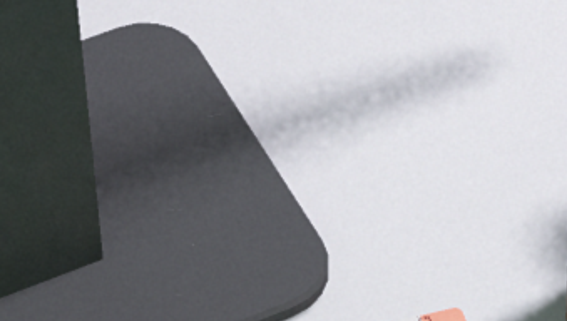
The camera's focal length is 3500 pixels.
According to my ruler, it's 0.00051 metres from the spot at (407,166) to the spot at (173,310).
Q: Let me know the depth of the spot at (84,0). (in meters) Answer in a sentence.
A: The depth is 1.5 metres.
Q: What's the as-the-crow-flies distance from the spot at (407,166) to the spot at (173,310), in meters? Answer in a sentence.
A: About 0.12 metres, going by the photo. Is 0.00051 metres a typo?
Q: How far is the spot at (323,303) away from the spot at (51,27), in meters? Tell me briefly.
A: Around 0.18 metres, point to point.
